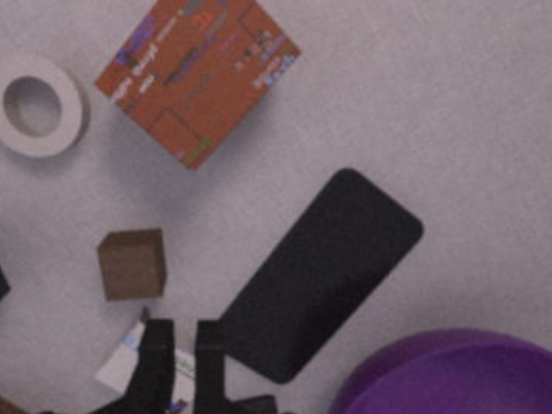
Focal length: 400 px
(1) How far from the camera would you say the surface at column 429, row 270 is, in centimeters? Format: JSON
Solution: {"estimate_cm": 29.7}
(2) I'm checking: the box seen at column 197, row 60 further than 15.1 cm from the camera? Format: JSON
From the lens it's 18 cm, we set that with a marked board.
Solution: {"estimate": true}
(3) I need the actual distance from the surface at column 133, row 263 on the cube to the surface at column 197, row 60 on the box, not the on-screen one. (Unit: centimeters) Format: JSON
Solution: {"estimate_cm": 11.8}
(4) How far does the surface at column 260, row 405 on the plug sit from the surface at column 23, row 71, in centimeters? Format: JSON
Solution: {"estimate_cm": 27.3}
